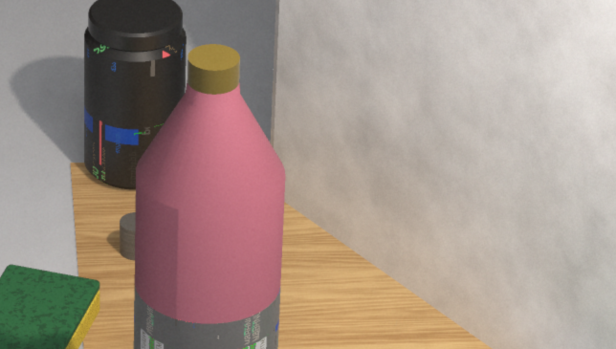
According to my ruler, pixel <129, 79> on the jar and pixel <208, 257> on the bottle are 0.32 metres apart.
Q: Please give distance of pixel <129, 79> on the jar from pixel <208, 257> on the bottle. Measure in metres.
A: 0.32 metres
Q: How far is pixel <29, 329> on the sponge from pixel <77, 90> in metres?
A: 0.29 metres
